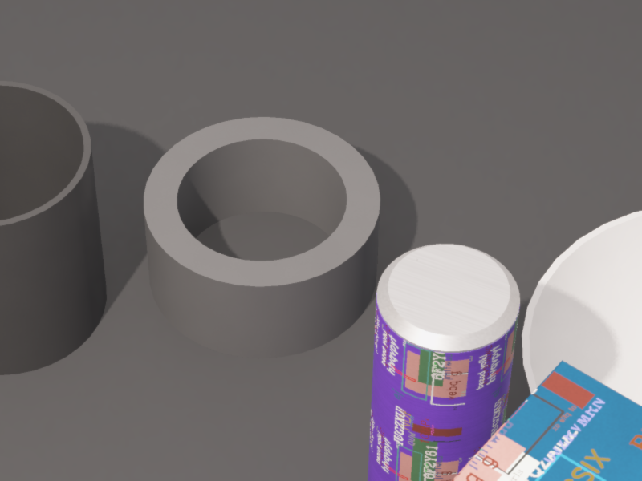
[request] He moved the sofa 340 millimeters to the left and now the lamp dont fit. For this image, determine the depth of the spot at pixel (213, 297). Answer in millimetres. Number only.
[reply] 841
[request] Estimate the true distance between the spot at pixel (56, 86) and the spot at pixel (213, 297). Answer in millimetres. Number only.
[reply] 198
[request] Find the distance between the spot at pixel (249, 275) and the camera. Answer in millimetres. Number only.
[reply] 835
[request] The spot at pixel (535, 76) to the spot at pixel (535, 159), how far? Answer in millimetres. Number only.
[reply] 61
